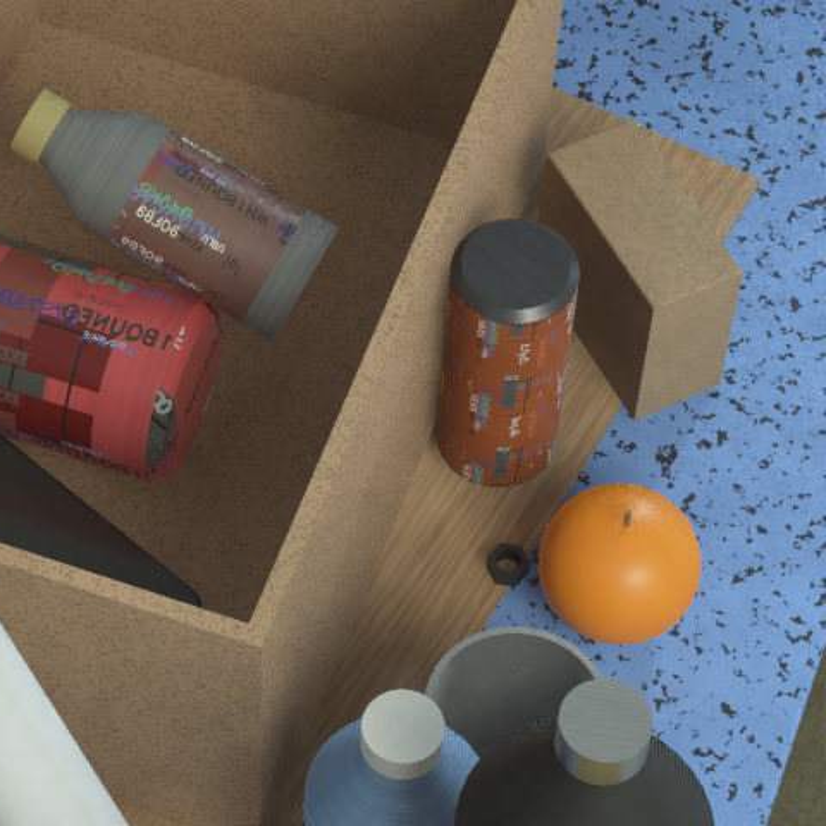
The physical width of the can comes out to 0.05 metres.
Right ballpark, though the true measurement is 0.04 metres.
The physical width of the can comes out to 0.04 metres.
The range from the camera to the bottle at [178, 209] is 1.1 metres.
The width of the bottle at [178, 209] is 0.04 metres.
